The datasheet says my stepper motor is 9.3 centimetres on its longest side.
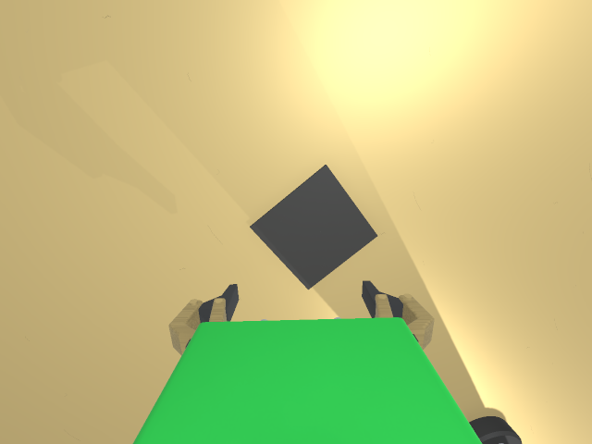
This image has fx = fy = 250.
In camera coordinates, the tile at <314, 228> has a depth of 20.2 centimetres.
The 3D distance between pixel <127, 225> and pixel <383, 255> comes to 21.1 centimetres.
